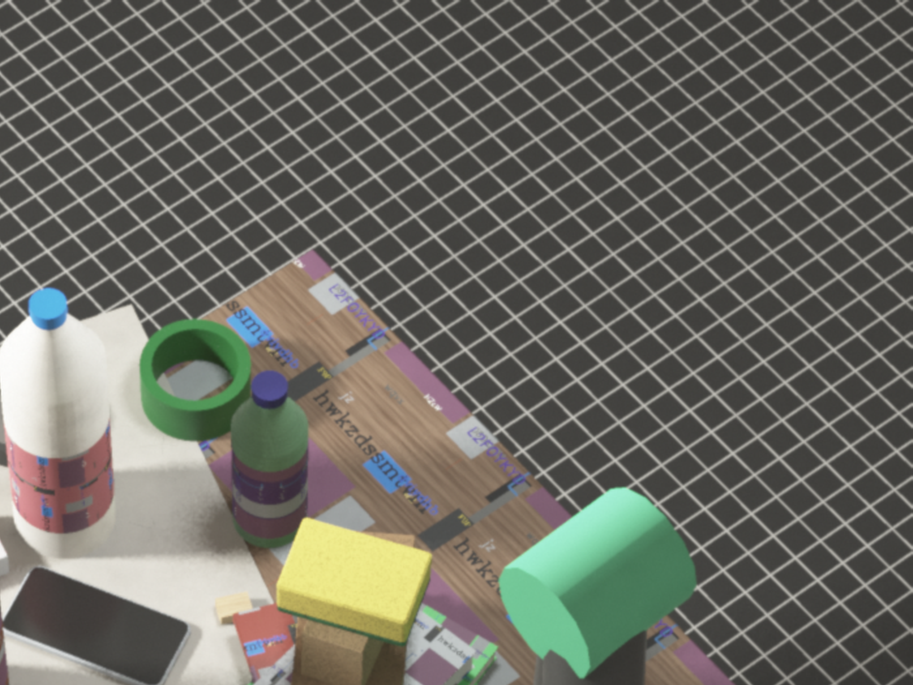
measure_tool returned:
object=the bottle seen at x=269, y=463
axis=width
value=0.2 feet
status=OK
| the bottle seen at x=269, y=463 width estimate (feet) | 0.2 |
